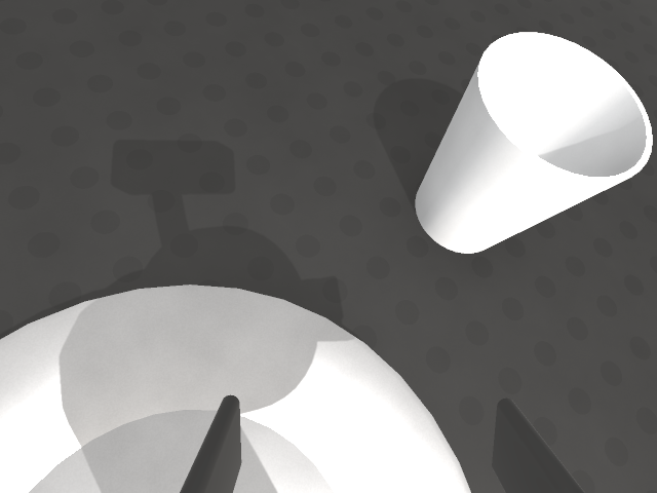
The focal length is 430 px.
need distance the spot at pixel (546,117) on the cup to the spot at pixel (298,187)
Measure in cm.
14.6 centimeters
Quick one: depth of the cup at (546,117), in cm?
23.8 centimeters
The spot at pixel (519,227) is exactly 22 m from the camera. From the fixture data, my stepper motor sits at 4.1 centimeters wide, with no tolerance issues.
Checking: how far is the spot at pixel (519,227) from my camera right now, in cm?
I think there's been a mix-up: it looks like 22.4 centimeters, not 22 m.
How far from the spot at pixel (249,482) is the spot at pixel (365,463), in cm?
5.3 centimeters
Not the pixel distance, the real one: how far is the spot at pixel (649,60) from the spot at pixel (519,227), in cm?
31 centimeters
